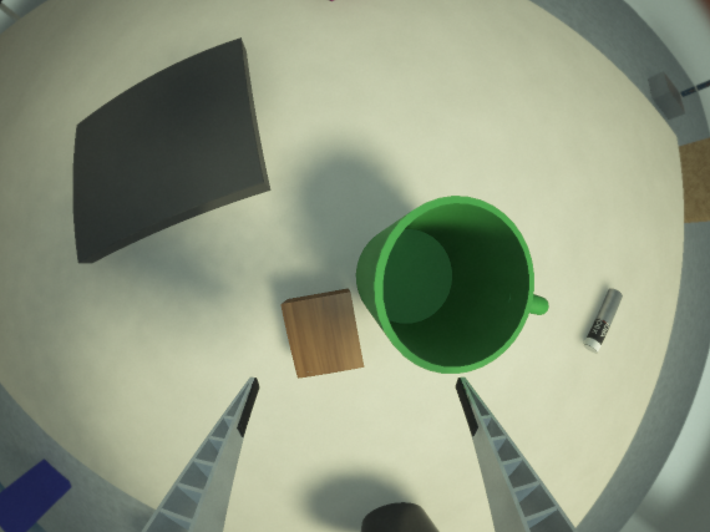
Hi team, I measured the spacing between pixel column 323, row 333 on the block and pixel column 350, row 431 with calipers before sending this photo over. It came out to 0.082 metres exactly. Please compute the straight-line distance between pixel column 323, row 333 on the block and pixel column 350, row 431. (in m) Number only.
0.082
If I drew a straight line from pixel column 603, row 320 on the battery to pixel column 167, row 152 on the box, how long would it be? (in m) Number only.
0.352
